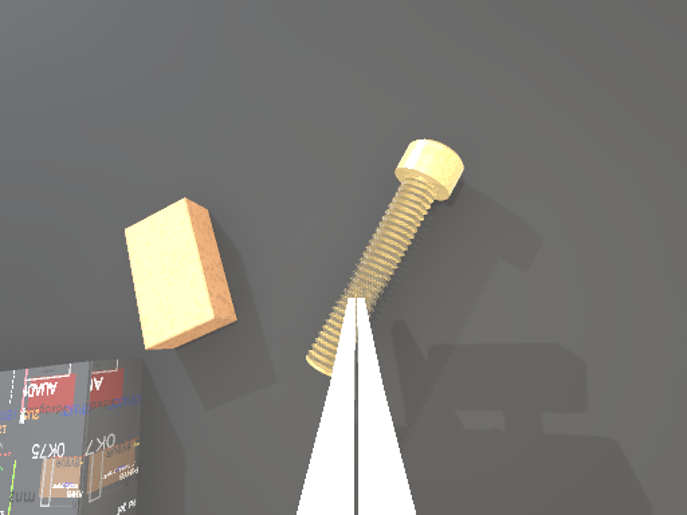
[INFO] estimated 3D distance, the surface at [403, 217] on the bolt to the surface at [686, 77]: 0.156 metres.
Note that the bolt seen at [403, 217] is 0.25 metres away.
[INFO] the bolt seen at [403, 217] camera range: 0.25 metres.
